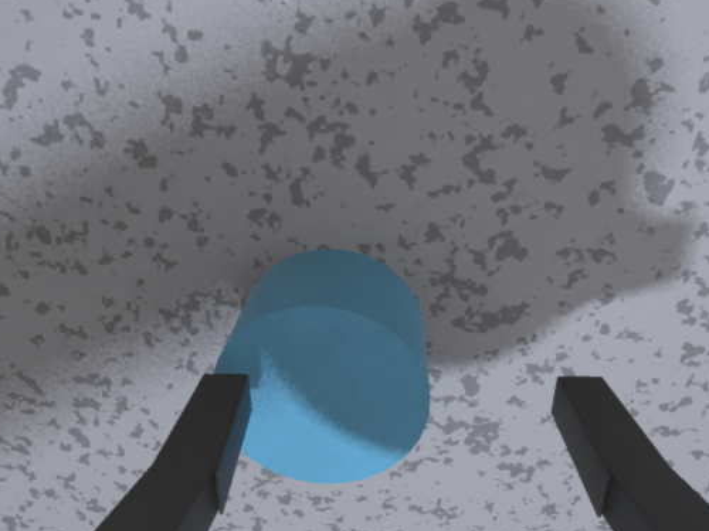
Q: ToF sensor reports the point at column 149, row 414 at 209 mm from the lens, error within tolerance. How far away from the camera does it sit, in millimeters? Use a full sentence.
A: Seen from the camera, the point at column 149, row 414 lies at a depth of 209 mm.
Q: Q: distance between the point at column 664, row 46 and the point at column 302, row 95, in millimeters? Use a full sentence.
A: The 3D distance between the point at column 664, row 46 and the point at column 302, row 95 comes to 94 mm.
